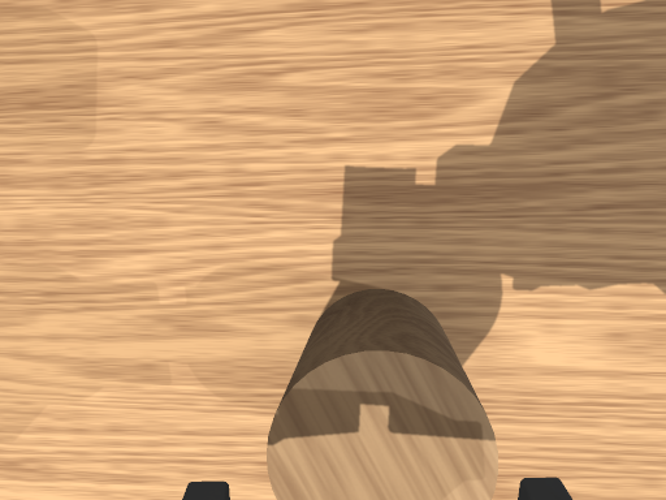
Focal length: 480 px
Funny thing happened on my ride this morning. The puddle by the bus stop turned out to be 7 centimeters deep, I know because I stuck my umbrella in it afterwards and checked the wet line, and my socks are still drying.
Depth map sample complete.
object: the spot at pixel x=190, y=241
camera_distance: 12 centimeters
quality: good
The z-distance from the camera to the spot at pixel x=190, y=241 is 12 centimeters.
